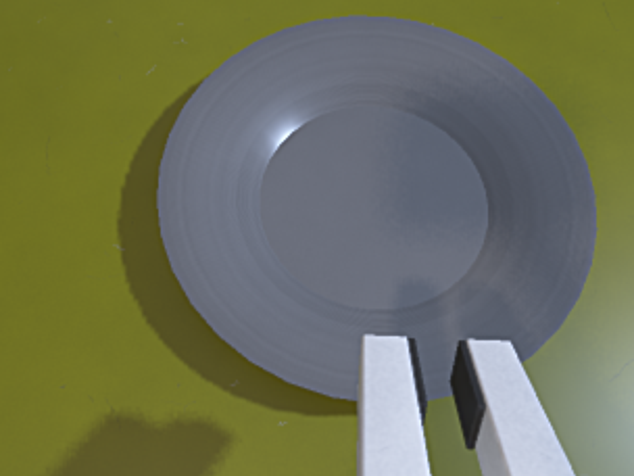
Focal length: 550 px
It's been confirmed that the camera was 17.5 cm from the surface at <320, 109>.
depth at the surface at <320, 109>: 17.5 cm.
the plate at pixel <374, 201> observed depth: 16.3 cm.
